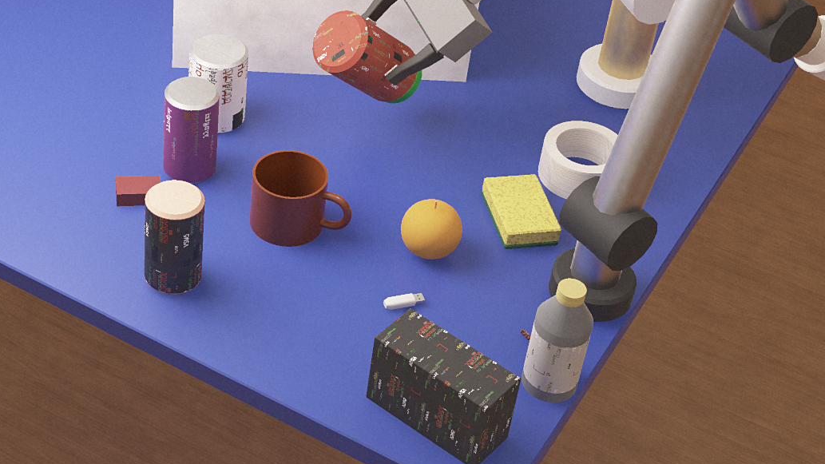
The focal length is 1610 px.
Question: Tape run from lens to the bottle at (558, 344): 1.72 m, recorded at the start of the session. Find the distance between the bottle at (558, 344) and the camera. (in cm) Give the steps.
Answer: Distance from the camera ≈ 172.0 cm (as stated)
So the depth is 172.0 cm.
